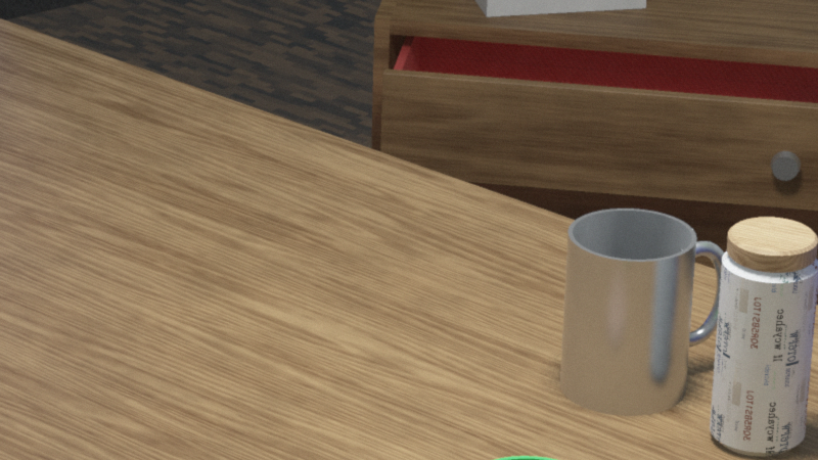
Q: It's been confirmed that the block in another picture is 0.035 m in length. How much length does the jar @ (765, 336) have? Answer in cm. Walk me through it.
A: Depth: about 229.8 cm
Opposite edges: (754, 455), (774, 218)
Size in pixels = sqrt((774 - 754)^2 + (455 - 218)^2) = 238 px
Focal length: about 3530 px
True size = depth * size in pixels / focal length = 229.8 * 238 / 3530 = 15.5 cm
